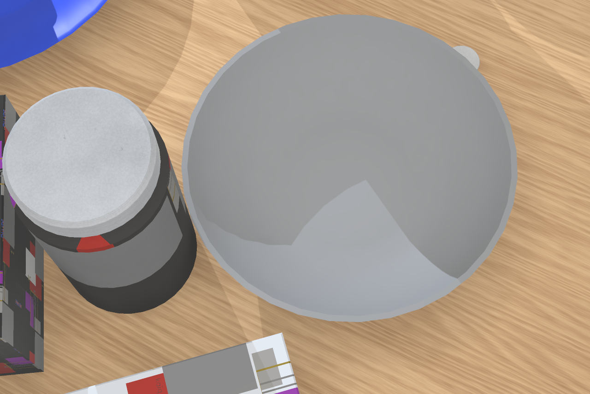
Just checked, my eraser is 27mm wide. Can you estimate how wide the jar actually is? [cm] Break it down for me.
Distance ~ 42.6 cm
Endpoints: (43, 248), (166, 149)
Span in the image = sqrt((166 - 43)**2 + (248 - 149)**2) = 158 px
Focal length ~ 1000 px
Real span = distance * span in the image / focal length = 42.6 * 158 / 1000 = 6.7 cm
